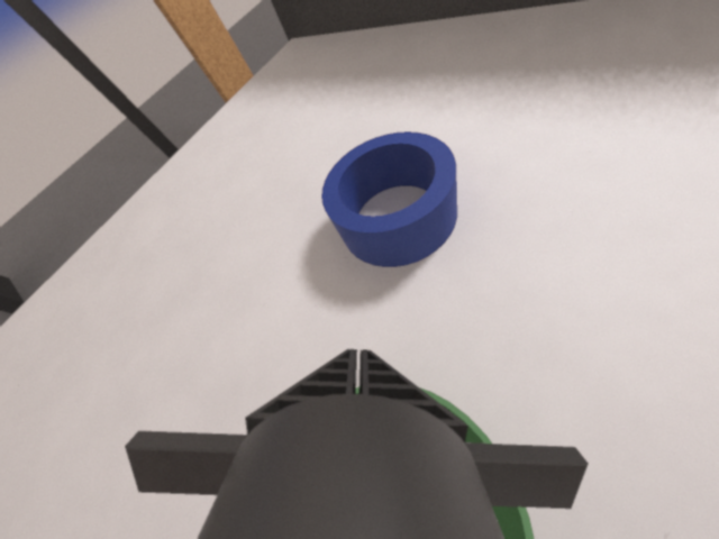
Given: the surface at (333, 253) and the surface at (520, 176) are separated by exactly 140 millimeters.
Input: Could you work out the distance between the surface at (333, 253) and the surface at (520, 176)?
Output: 140 millimeters.
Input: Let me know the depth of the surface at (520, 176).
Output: 191 millimeters.
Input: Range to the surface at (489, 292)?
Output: 159 millimeters.
